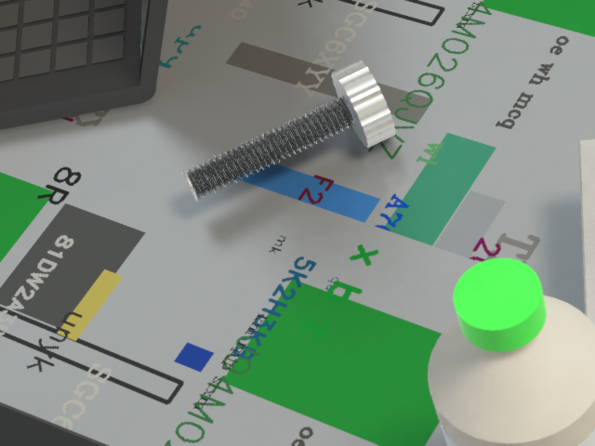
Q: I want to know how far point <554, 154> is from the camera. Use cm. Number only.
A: 88.7
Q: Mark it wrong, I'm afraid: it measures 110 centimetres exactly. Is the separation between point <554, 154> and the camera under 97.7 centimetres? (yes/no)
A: No
